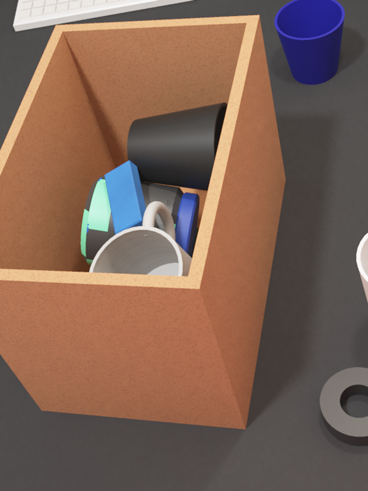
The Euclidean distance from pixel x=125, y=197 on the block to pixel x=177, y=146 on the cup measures 6.5 cm.
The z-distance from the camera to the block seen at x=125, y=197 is 73.2 cm.
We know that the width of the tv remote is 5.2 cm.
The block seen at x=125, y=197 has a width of 3.1 cm.
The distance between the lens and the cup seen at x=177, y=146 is 73.7 cm.
